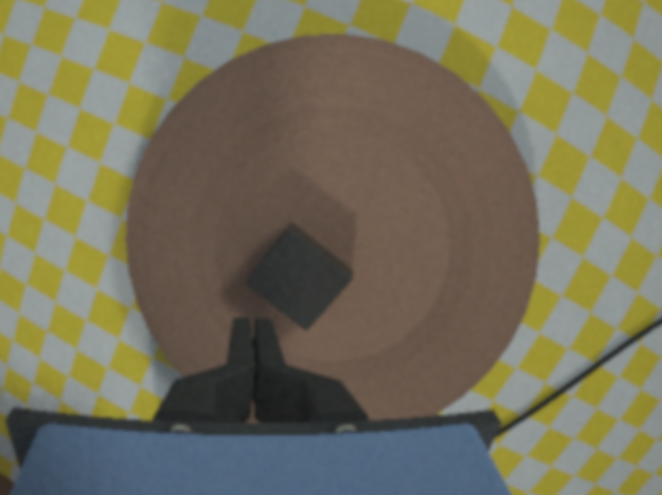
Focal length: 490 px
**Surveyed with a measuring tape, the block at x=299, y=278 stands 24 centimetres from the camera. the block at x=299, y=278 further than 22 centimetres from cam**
Yes.

